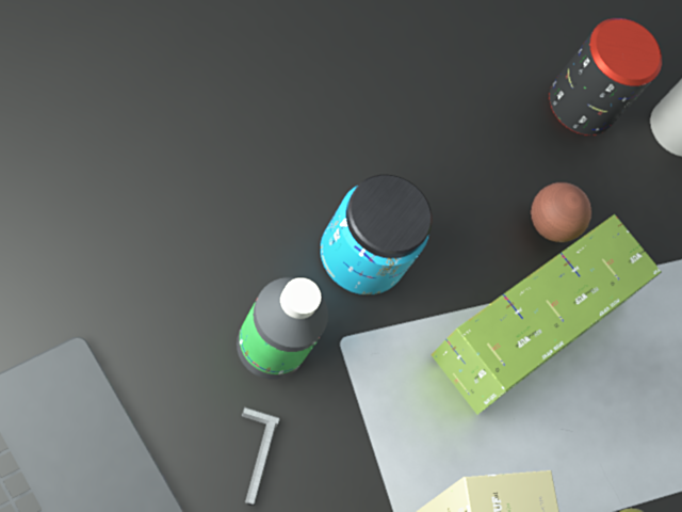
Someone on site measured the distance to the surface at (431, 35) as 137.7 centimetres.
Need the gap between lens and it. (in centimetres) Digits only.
137.7
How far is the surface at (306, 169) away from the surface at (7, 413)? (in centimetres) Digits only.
36.1
